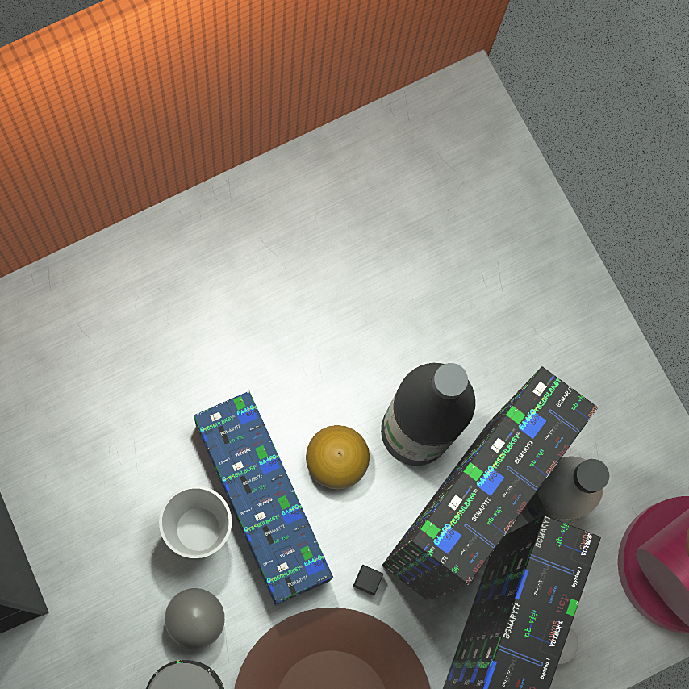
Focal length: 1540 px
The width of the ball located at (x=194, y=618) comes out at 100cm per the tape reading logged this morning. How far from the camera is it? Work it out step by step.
100cm can't be right, so I'll go by the picture.
Actual span: about 6.0 cm
Endpoints: (173, 639), (215, 597)
Apparent span = sqrt((215 - 173)^2 + (639 - 597)^2) = 59 px
Depth = focal length * actual span / apparent span = 1540 * 6.0 / 59 = 156.6 cm
